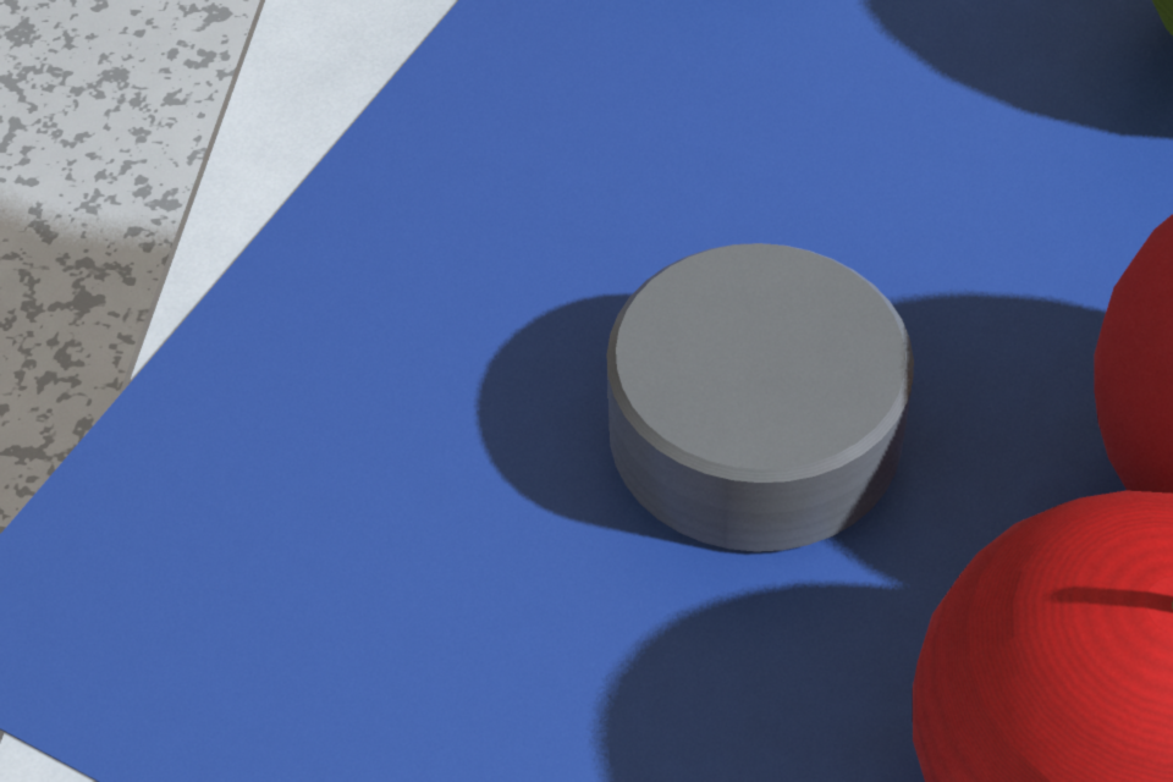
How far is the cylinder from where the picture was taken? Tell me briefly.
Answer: 32.4 cm from the camera.
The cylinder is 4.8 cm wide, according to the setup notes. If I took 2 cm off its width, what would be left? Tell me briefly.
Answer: That comes to 2.8 cm.
